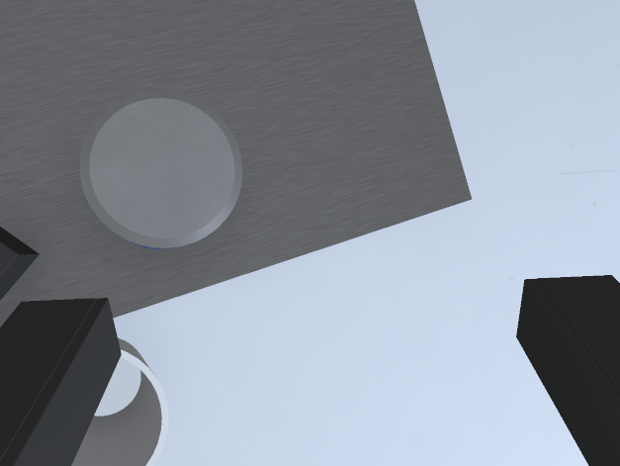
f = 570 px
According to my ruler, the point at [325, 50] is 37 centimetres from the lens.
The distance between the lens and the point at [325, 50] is 37 centimetres.
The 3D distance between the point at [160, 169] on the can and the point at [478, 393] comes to 28 centimetres.
